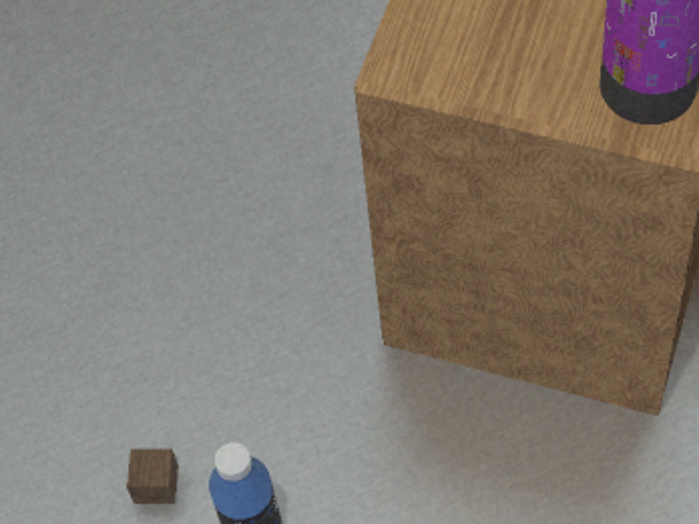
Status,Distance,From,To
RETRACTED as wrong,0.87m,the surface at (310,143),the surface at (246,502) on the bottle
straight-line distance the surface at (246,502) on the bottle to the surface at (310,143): 0.48m
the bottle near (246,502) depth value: 1.51m
